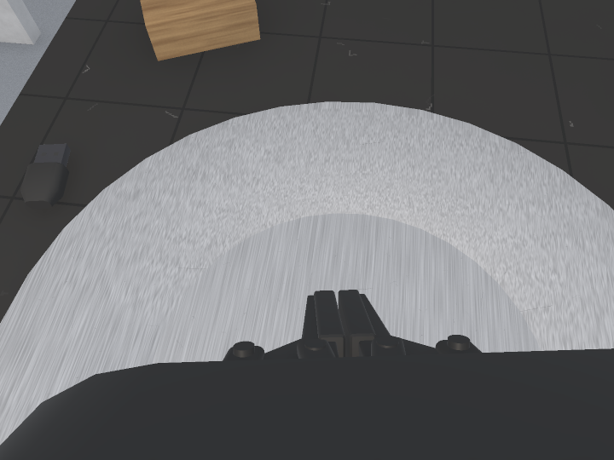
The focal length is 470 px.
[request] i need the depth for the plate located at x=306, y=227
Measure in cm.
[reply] 18.8 cm
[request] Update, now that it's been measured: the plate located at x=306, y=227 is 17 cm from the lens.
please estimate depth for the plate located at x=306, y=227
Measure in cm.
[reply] 17 cm
